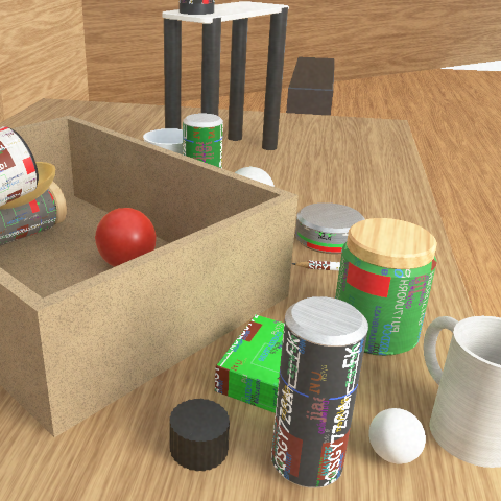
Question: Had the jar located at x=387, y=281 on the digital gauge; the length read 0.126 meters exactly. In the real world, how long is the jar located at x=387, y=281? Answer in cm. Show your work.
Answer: Physical size = 12.6 cm, as given
There's nothing to calculate: the length is 12.6 cm.
